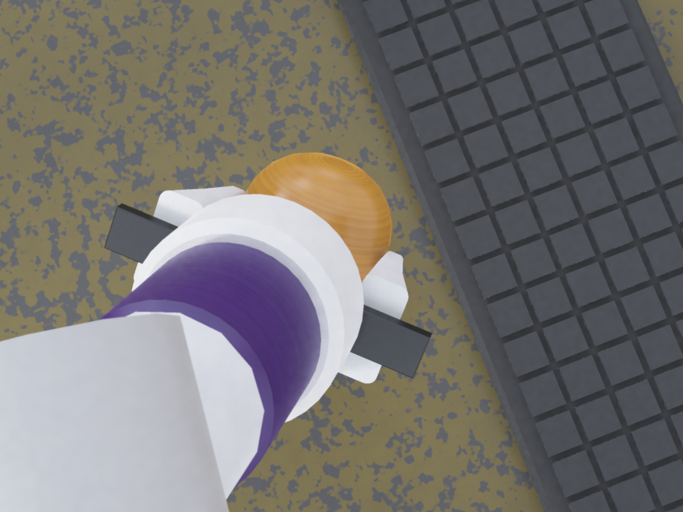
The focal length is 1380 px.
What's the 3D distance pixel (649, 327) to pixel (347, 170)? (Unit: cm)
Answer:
17.9 cm
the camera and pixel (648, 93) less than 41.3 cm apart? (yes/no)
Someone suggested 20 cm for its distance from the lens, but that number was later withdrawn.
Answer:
no
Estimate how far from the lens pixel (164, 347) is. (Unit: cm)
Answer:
30.3 cm
